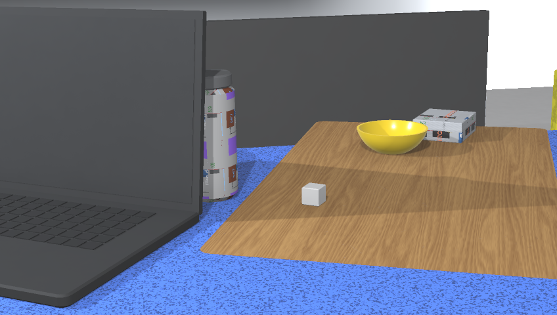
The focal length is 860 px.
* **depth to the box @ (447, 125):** 120.7 centimetres
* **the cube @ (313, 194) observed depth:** 95.1 centimetres
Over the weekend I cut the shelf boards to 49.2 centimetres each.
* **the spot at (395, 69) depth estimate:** 154.6 centimetres
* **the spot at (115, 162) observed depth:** 94.2 centimetres
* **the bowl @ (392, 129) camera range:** 121.1 centimetres
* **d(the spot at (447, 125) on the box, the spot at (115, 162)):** 49.6 centimetres
